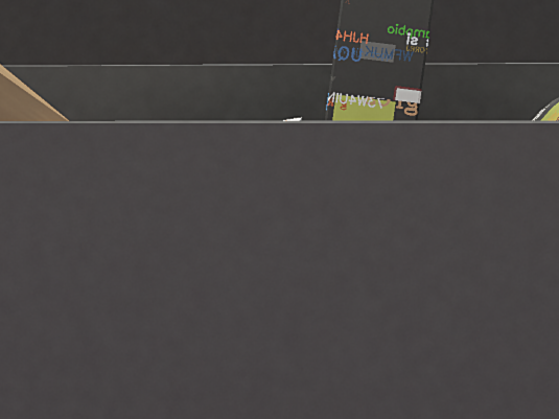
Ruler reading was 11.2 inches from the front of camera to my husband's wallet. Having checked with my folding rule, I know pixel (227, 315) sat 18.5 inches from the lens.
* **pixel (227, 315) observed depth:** 18.5 inches
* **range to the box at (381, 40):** 24.4 inches
